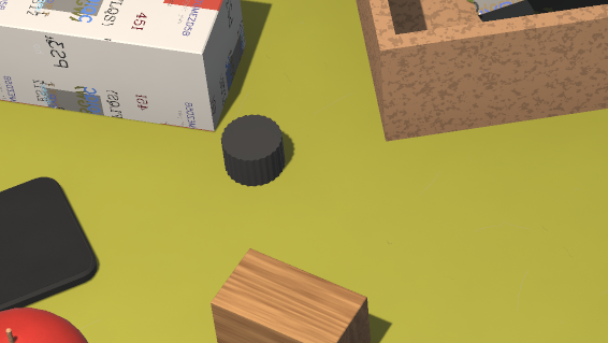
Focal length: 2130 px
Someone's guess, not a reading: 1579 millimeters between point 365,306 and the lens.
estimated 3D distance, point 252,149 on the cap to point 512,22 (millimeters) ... 158
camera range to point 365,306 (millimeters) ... 1082
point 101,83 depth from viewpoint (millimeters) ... 1199
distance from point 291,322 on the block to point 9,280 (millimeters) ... 166
